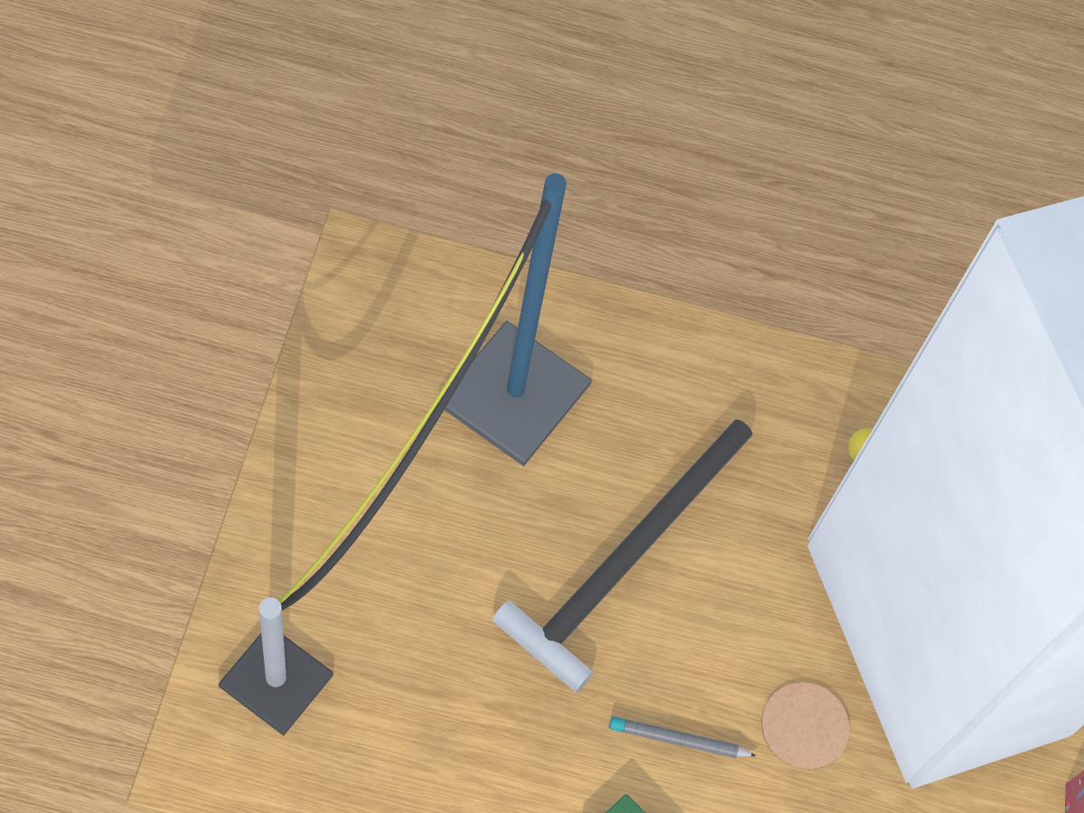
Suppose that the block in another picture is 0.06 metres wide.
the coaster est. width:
0.09 metres
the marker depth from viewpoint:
1.99 metres
